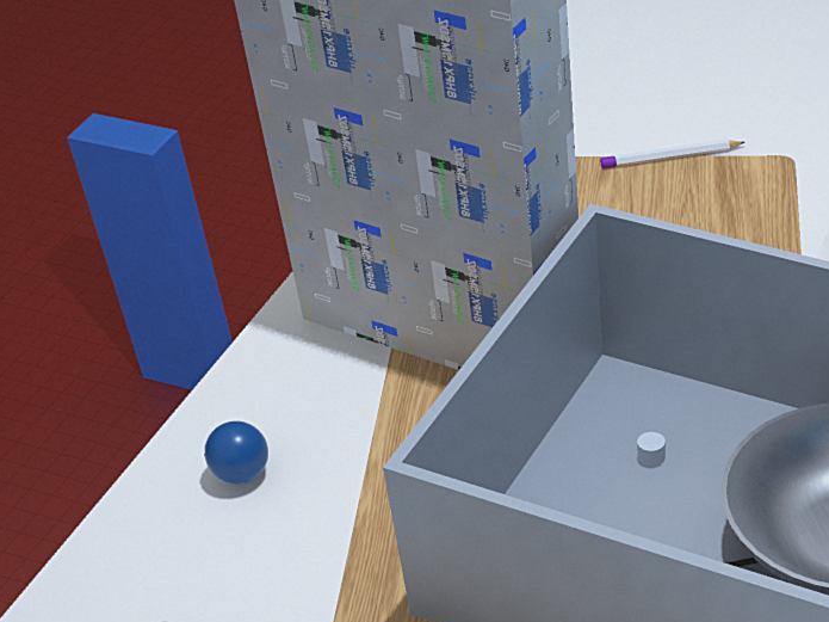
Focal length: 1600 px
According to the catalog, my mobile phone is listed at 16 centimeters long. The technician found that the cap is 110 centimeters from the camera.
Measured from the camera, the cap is 110 centimeters away.
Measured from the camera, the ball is 109 centimeters away.
